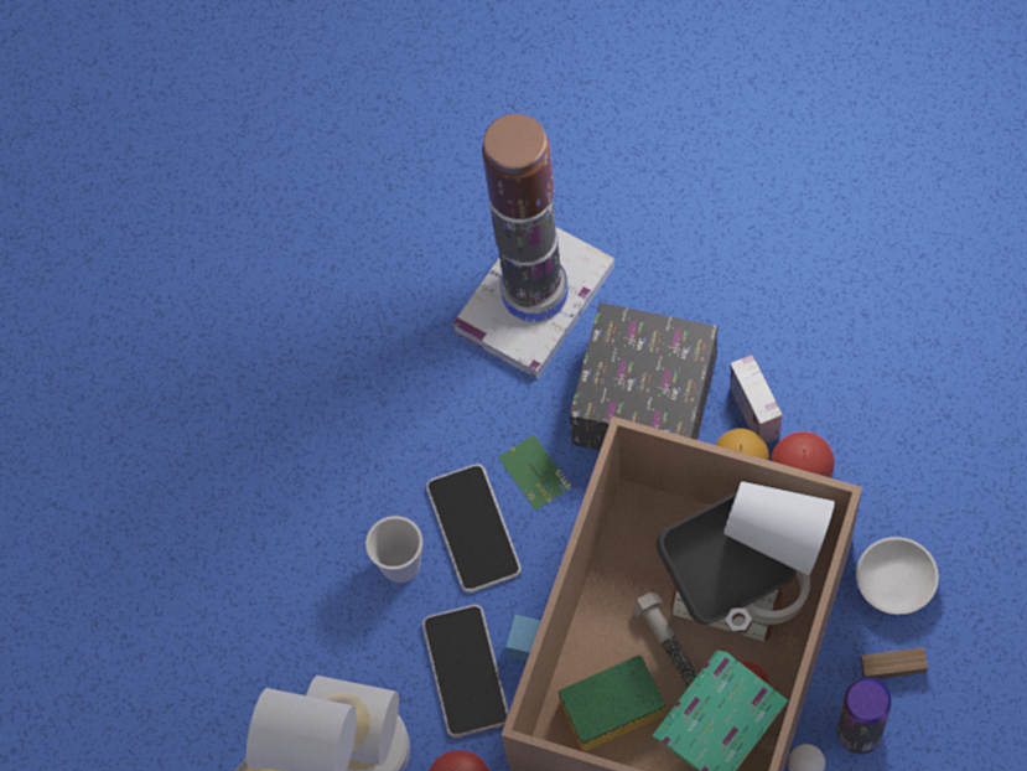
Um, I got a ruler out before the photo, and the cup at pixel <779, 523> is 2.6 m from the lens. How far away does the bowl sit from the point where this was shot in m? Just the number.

2.77

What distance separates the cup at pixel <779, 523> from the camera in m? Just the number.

2.6

